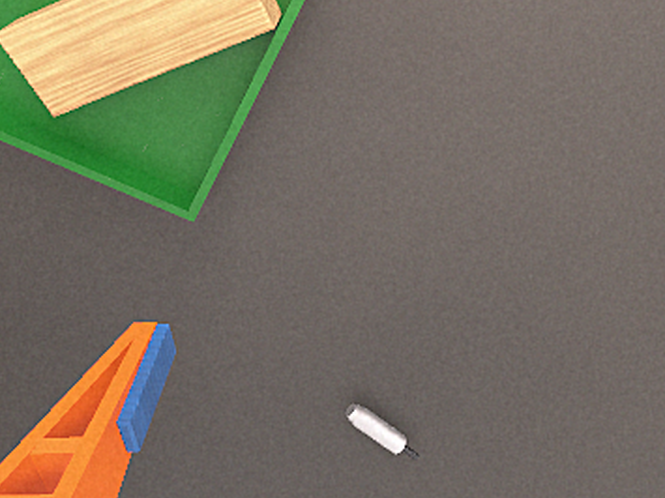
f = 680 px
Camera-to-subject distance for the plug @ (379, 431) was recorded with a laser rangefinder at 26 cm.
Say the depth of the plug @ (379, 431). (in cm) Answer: 26 cm
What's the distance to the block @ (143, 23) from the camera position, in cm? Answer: 16.5 cm
